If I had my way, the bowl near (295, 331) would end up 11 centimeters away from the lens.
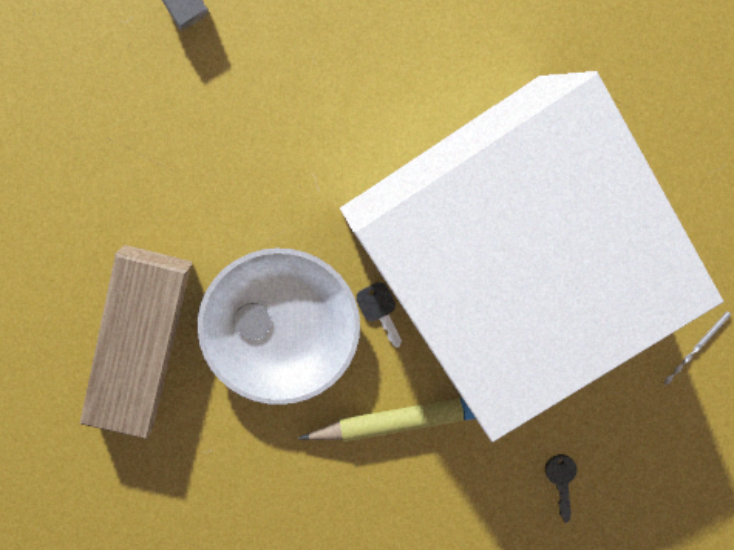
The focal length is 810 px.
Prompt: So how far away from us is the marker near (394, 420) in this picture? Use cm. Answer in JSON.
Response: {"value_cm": 49}

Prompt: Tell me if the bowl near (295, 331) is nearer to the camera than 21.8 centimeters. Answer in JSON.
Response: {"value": false}

